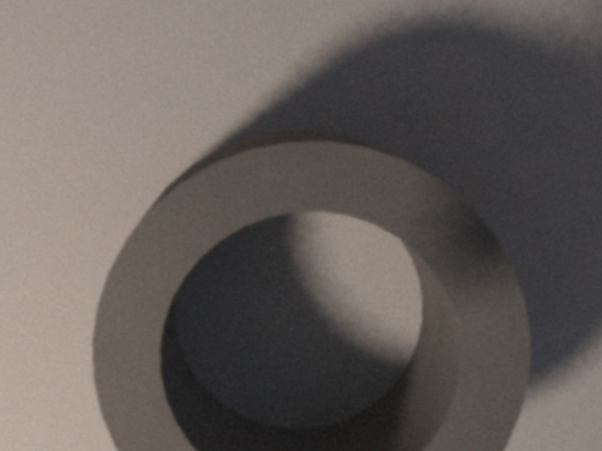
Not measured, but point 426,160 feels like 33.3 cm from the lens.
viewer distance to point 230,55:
25.7 cm.
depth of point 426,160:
26.6 cm.
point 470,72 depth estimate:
26.3 cm.
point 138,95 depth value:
25.7 cm.
